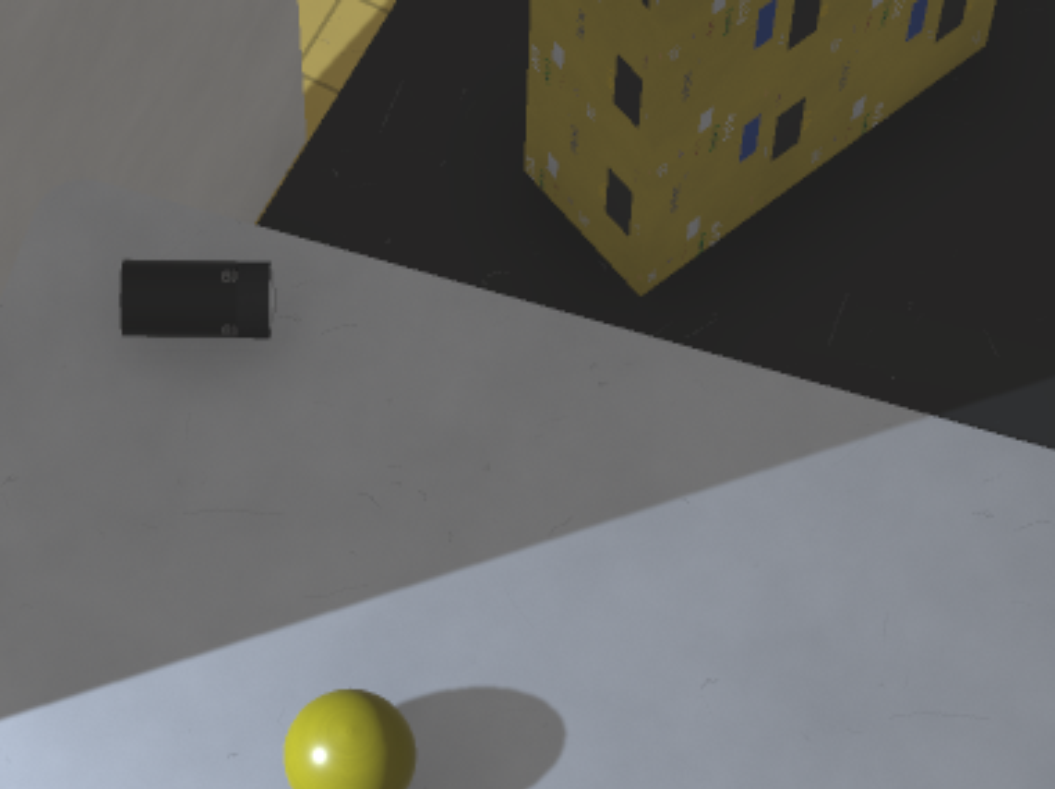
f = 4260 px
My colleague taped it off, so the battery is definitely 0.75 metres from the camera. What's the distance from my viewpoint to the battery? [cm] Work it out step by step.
Depth ≈ 75.0 cm (your figure)
There's nothing to calculate: the depth is 75.0 cm.
